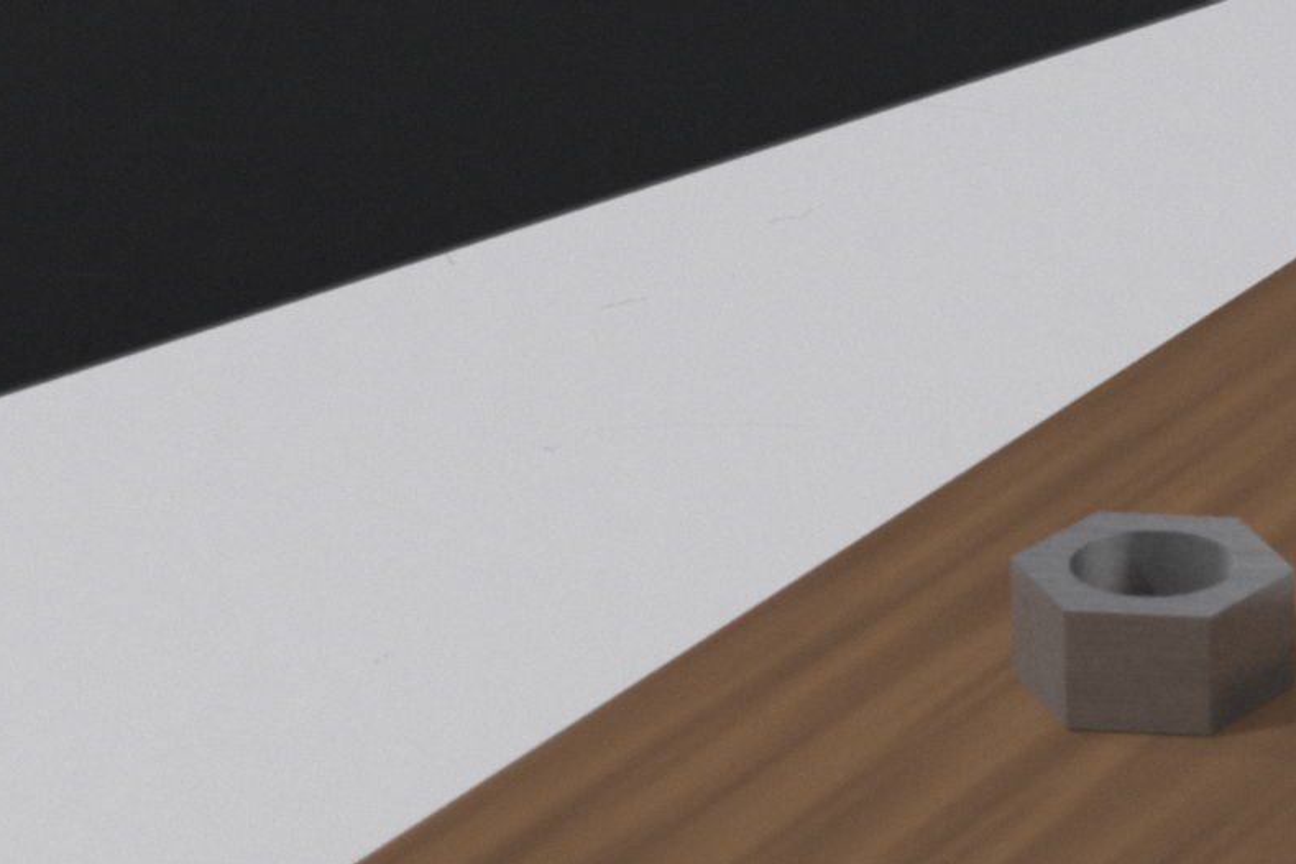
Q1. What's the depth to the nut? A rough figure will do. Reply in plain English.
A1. The depth of the nut is 46 cm.

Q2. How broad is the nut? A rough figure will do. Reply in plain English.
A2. For the nut, the width is 2 cm.

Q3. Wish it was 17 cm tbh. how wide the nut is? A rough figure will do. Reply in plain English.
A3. The true width of the nut is 2 cm.

